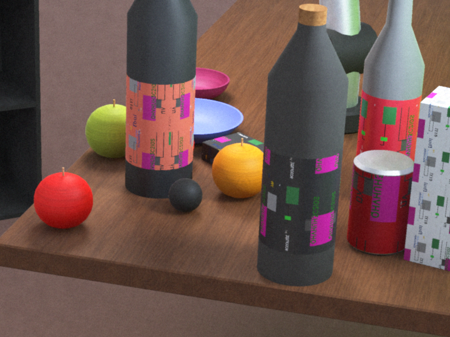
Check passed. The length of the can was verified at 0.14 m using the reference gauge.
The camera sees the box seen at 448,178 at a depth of 1.57 m.
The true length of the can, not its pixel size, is 0.14 m.
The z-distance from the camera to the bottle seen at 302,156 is 1.49 m.
